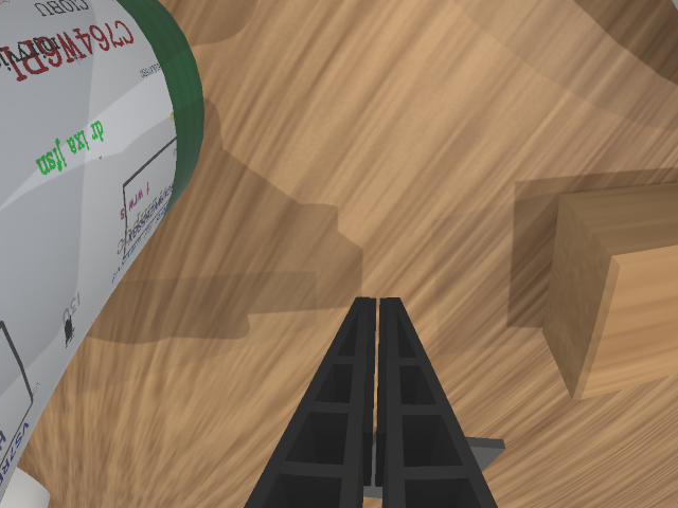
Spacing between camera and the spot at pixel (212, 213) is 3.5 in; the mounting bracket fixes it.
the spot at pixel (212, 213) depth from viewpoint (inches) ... 3.5
